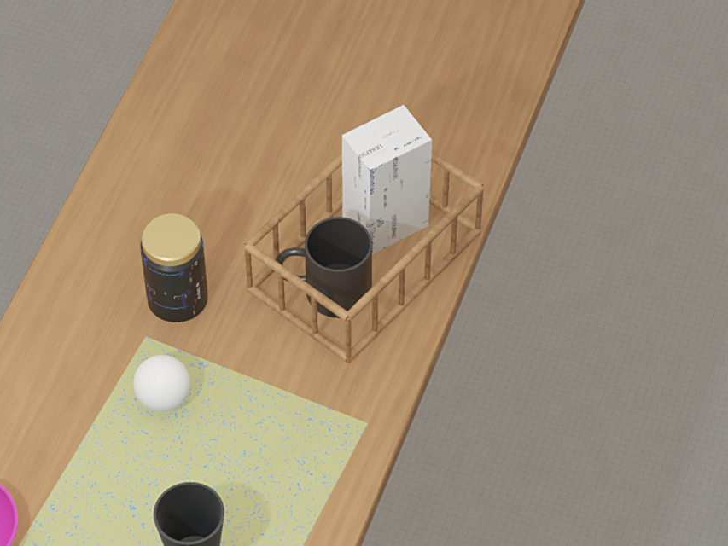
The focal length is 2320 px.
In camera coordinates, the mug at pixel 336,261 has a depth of 2.84 m.
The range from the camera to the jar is 2.71 m.
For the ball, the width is 0.07 m.
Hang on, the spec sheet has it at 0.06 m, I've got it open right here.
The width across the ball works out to 0.06 m.
